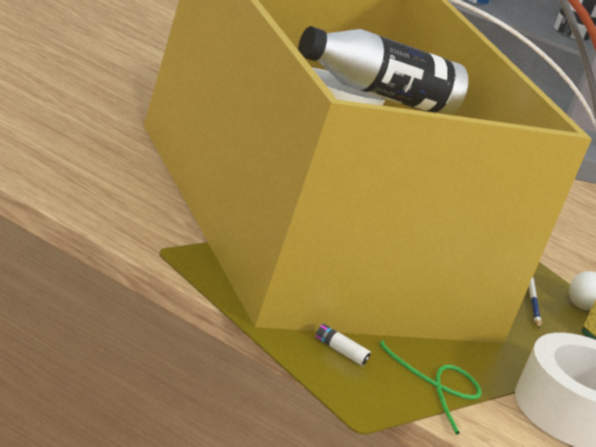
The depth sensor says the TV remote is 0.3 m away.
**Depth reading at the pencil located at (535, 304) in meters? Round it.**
Looks like 1.5 m.

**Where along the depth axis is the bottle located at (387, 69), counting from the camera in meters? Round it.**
1.4 m from the camera.

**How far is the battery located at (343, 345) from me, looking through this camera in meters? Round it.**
It's roughly 1.3 m from the lens.

